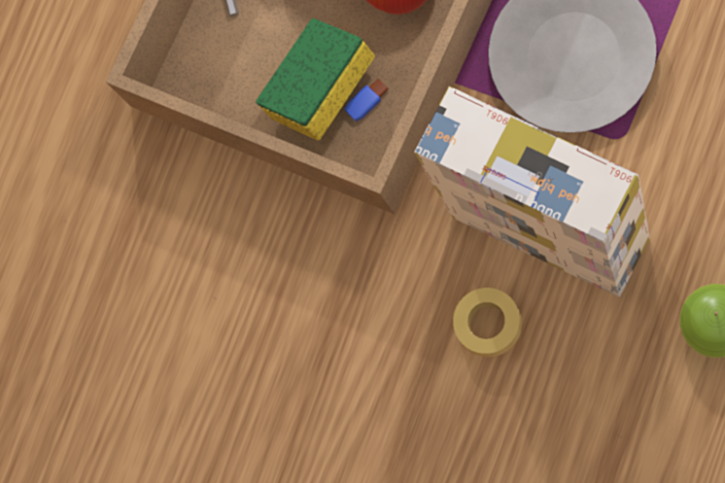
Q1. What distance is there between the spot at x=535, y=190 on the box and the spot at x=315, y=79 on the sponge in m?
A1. It's about 0.3 metres.

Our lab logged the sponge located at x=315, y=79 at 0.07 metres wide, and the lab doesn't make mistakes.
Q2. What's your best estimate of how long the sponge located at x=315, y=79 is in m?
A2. It's 0.1 metres long.

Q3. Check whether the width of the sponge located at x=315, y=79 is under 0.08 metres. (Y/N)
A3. Y.

